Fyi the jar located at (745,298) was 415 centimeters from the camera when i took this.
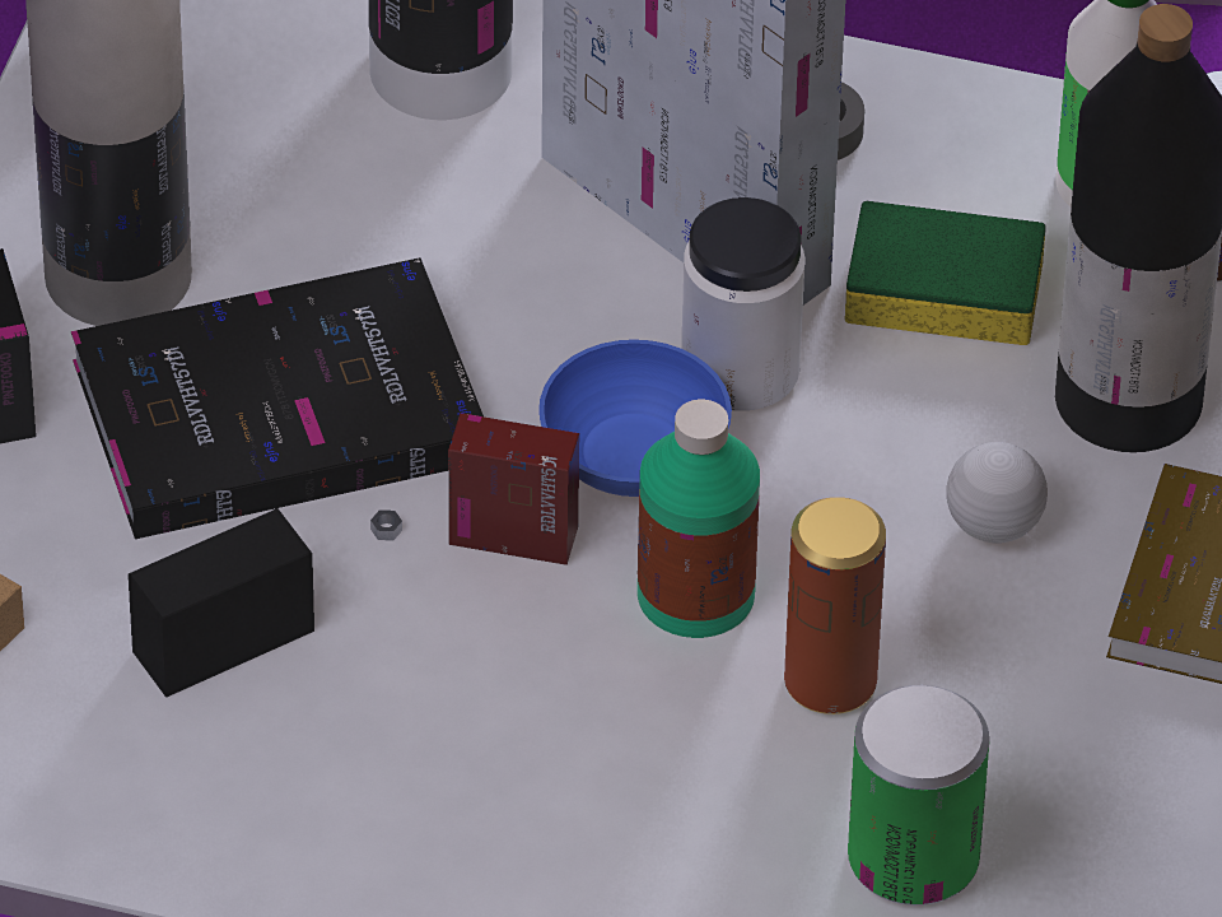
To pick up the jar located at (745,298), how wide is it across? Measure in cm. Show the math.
Depth ≈ 415.0 cm (as stated)
Endpoints: (682, 302), (802, 306)
Size in the image = √((802 - 682)² + (306 - 302)²) = 120 px
Focal length ≈ 7130 px
True size = depth · size in the image / focal length = 415.0 · 120 / 7130 = 7.0 cm
